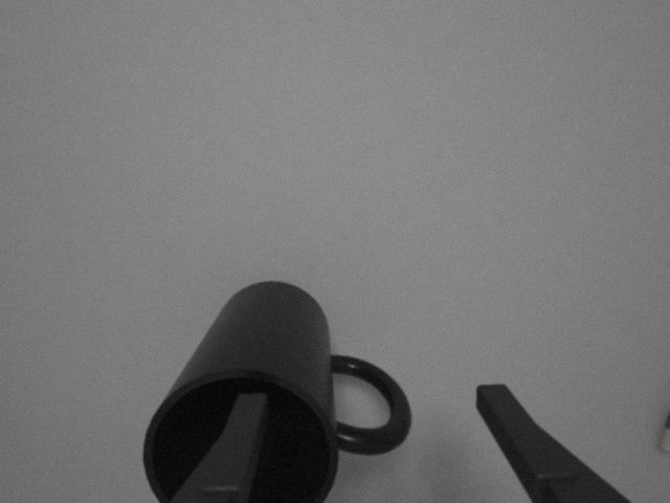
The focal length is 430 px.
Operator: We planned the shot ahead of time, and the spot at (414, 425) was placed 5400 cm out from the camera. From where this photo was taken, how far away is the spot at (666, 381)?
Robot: The spot at (666, 381) sits about 27.4 cm away.
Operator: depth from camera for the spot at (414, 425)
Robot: 5400 cm can't be right. It looks like about 27.3 cm.
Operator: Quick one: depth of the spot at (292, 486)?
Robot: It's roughly 17.2 cm from the lens.
